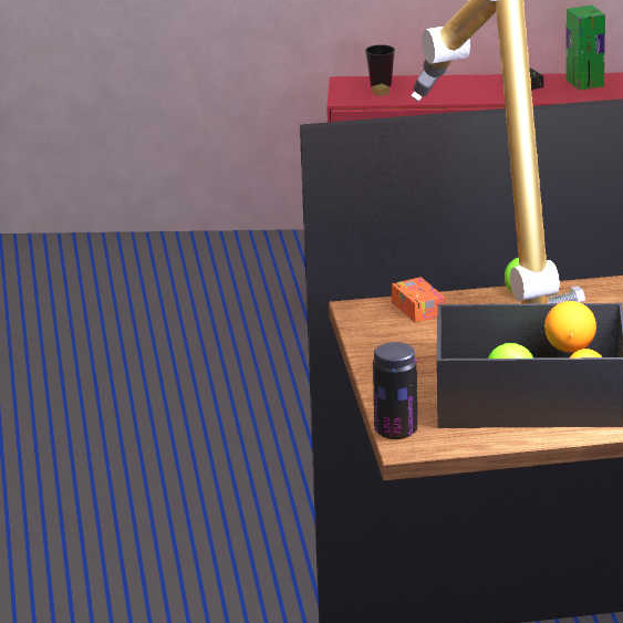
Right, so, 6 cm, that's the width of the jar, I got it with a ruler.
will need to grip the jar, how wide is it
No need to estimate: it's 6 cm.

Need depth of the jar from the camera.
The camera is 376 cm from the jar.

